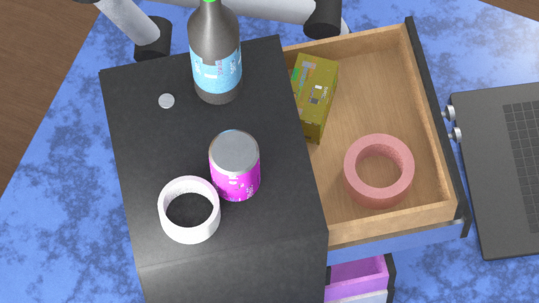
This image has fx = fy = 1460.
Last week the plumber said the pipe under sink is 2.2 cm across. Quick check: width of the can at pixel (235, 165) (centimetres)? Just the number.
7

